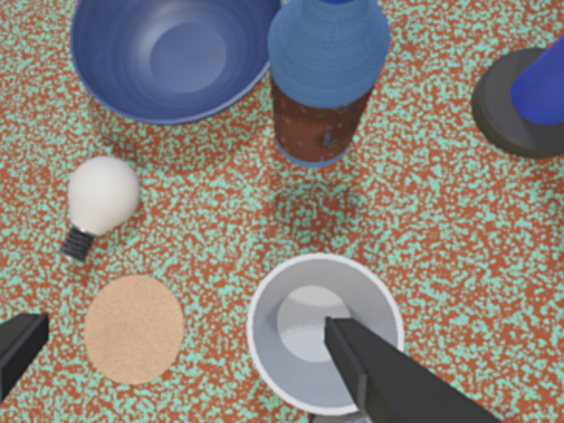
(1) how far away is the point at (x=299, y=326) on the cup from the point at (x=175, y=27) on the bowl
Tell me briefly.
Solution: 29.6 cm or so.
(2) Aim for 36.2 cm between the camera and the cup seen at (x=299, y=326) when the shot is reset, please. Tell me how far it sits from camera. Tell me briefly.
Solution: The cup seen at (x=299, y=326) sits about 34.7 cm away.
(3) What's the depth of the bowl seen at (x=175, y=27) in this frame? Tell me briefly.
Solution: The bowl seen at (x=175, y=27) sits about 40.1 cm away.
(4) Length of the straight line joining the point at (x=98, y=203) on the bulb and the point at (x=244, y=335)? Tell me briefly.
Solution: About 15.4 cm apart.
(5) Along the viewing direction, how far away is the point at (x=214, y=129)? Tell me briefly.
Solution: I'd estimate 38.4 cm.
